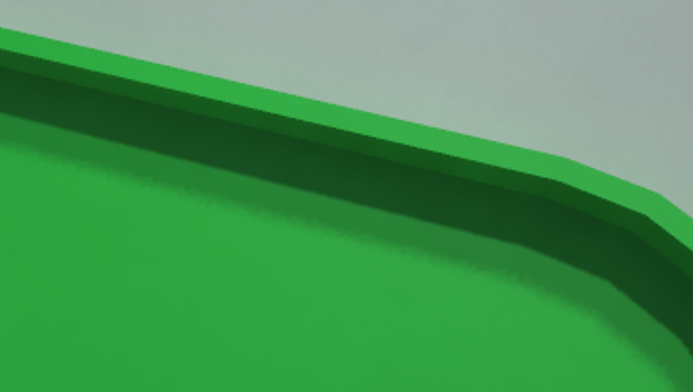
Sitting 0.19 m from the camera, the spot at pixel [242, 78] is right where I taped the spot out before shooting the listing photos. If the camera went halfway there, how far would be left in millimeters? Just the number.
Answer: 95
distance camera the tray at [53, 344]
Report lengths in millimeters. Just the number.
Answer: 171
